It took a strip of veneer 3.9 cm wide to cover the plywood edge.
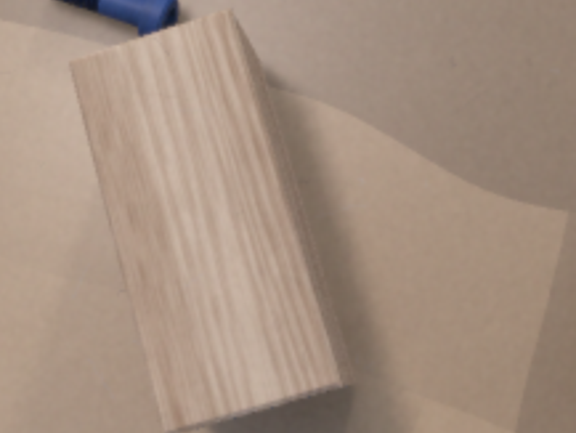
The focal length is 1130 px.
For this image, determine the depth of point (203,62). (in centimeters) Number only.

22.4

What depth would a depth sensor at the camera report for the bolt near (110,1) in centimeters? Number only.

26.4

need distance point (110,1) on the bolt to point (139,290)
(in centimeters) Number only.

8

